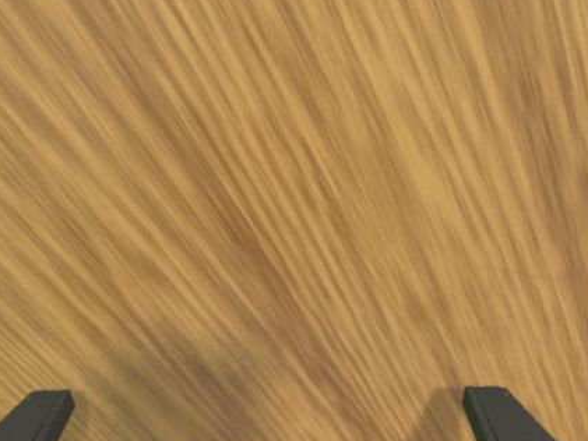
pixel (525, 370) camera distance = 111 millimetres.
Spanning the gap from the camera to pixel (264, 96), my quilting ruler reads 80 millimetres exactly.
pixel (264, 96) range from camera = 80 millimetres.
